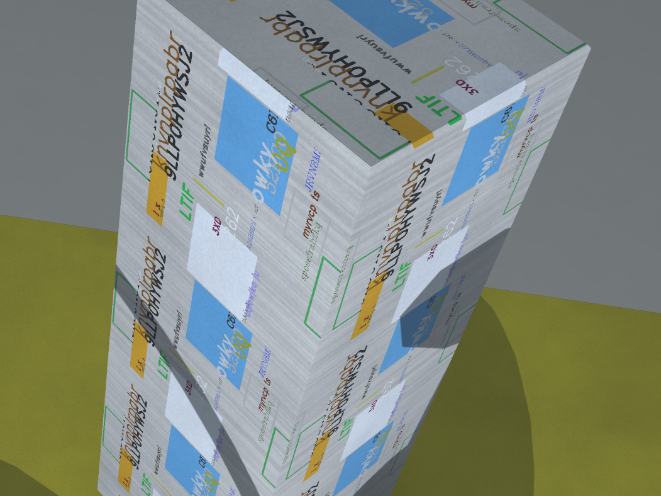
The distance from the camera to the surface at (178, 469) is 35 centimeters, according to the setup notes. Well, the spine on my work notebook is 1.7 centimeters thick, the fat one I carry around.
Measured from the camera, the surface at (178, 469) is 35 centimeters away.
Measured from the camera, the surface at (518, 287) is 161 centimeters away.
